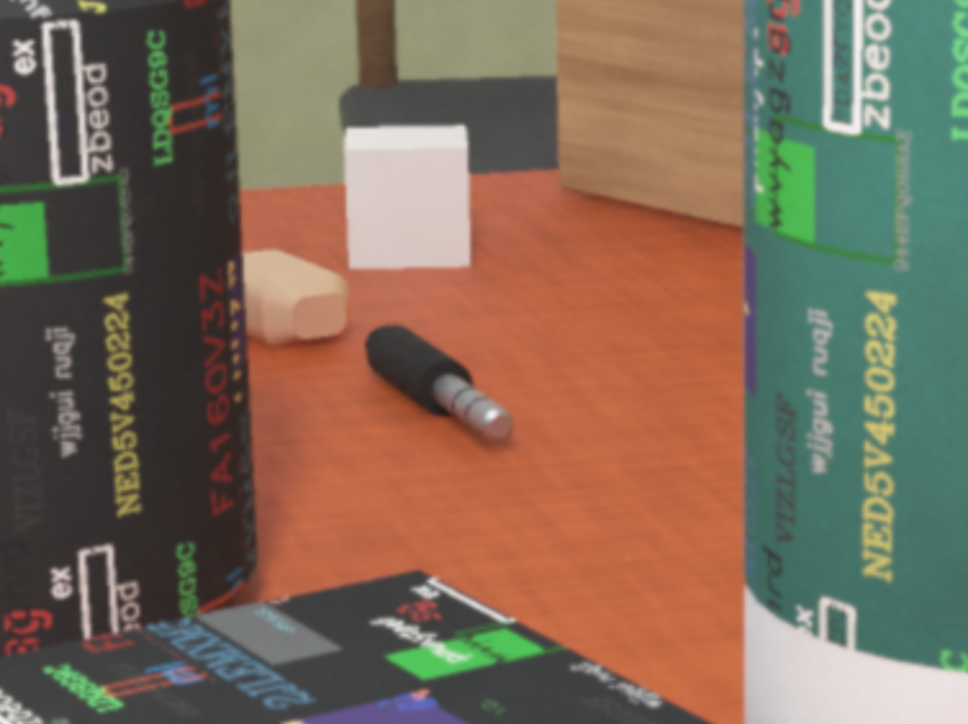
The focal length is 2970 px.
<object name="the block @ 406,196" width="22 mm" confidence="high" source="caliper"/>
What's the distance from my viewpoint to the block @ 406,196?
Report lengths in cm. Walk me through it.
Real size = 2.2 cm (from the question)
Endpoints: (348, 198), (469, 195)
Size in pixels = sqrt((469 - 348)^2 + (198 - 195)^2) = 121 px
Distance = focal length * real size / size in pixels = 2970 * 2.2 / 121 = 54.0 cm
